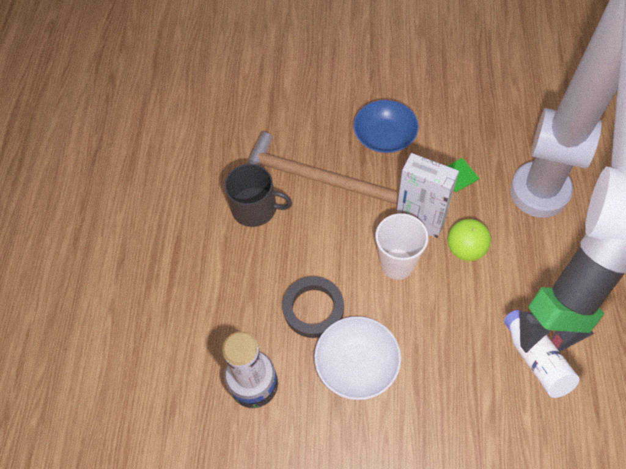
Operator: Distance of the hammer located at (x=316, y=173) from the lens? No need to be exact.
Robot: about 55 inches
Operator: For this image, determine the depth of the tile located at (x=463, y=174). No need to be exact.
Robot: about 55 inches
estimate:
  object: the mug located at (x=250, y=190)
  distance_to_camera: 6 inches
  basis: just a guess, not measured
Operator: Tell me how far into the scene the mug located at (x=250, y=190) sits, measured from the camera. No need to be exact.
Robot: about 55 inches
